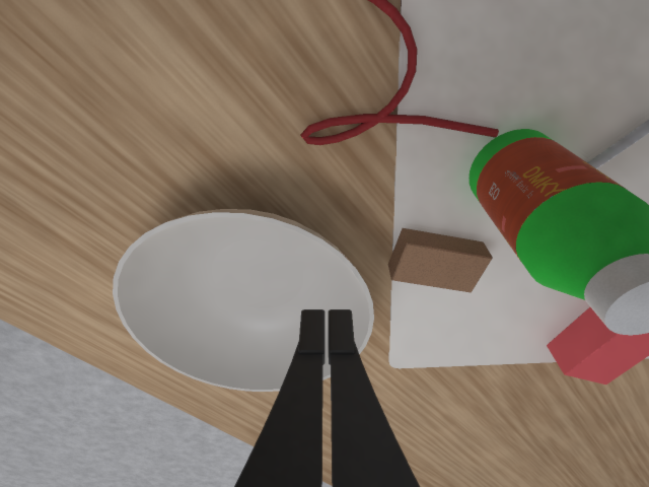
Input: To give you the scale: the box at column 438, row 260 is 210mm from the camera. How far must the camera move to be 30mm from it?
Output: 180mm
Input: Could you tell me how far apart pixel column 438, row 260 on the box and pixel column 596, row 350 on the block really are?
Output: about 143mm
